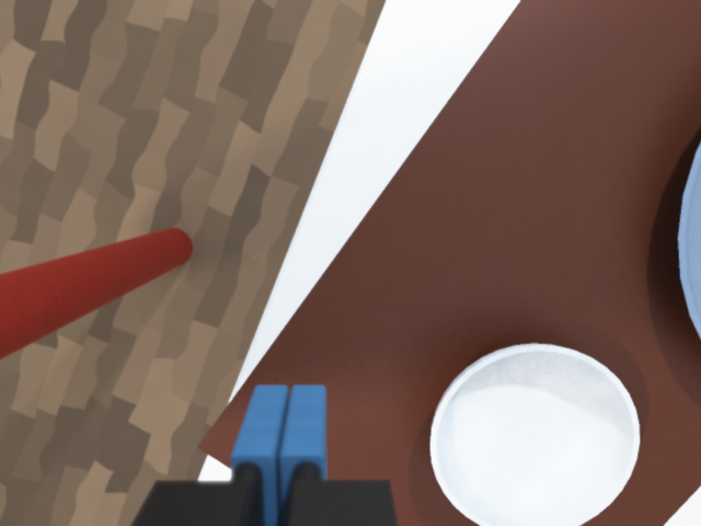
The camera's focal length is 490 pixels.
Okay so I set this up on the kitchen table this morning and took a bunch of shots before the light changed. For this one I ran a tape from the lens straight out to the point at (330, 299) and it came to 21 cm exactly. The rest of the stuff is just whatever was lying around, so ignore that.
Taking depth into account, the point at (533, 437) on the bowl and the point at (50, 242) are 87 cm apart.
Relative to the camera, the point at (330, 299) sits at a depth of 21 cm.
